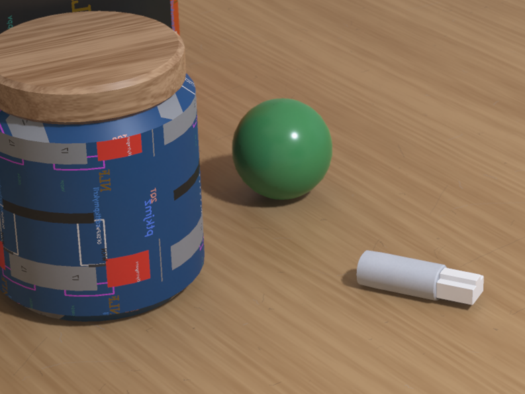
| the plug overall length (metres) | 0.049 |
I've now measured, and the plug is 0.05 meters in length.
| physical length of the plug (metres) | 0.05 |
